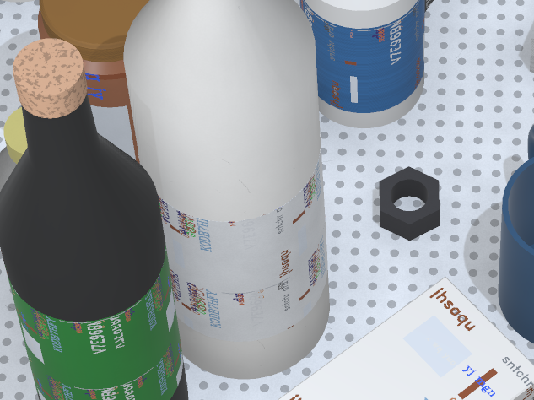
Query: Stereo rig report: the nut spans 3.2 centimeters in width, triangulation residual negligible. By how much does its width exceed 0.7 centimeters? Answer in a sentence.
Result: It works out to 2.5 centimeters.
